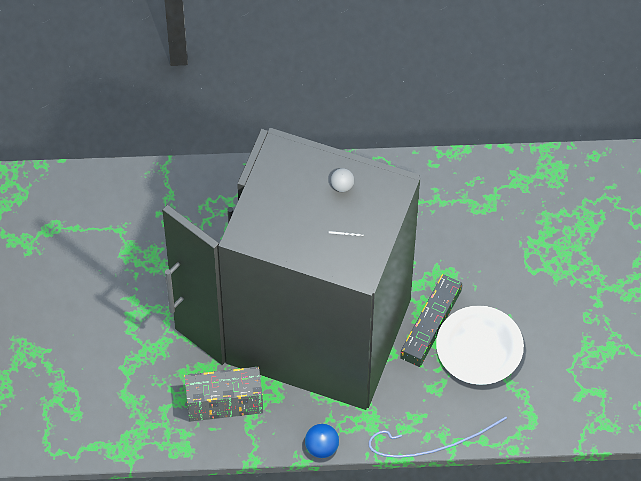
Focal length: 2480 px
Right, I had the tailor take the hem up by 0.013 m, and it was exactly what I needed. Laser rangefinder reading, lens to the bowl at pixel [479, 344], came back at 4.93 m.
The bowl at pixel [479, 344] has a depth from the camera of 4.93 m.
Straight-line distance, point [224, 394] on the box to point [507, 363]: 0.57 m.
